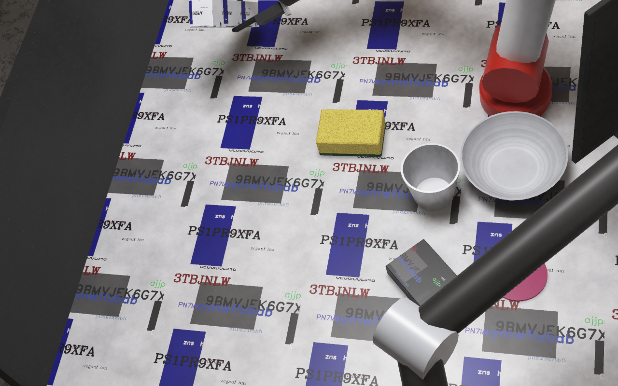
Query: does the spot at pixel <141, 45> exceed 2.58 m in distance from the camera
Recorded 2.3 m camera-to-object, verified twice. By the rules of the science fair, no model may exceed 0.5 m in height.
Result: Nope.
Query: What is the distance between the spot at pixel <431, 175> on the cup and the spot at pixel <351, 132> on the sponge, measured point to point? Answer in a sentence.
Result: The straight-line distance between the spot at pixel <431, 175> on the cup and the spot at pixel <351, 132> on the sponge is 0.19 m.
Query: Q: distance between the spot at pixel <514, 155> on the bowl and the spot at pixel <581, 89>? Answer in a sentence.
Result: In the real scene, the spot at pixel <514, 155> on the bowl and the spot at pixel <581, 89> are separated by 0.43 m, point to point.
